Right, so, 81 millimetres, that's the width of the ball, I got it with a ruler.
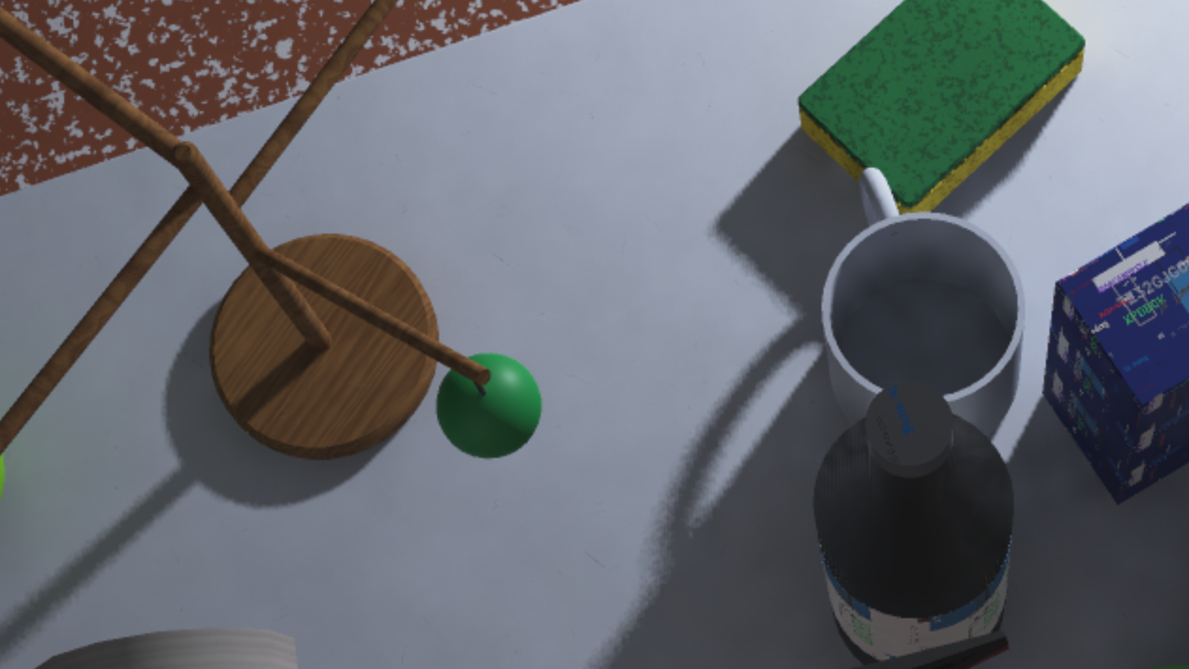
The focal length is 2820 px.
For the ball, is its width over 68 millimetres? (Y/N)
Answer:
Y.
